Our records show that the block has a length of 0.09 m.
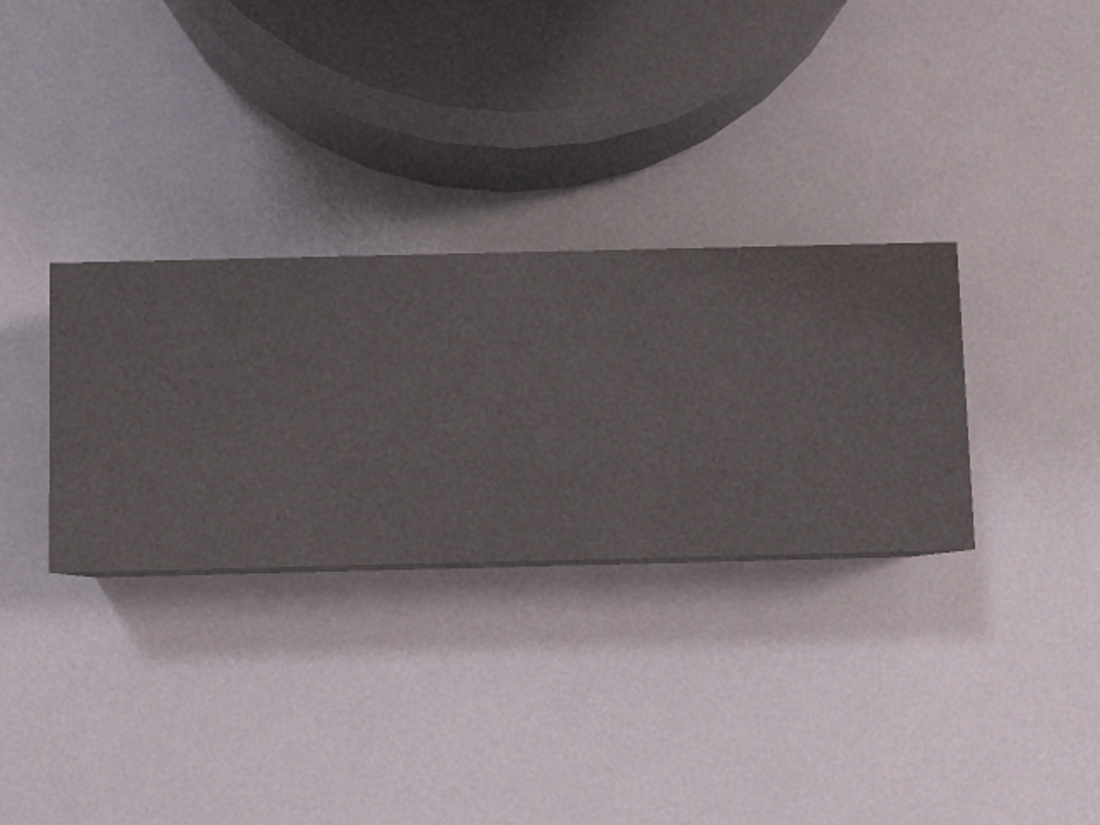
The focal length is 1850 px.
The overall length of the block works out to 0.09 m.
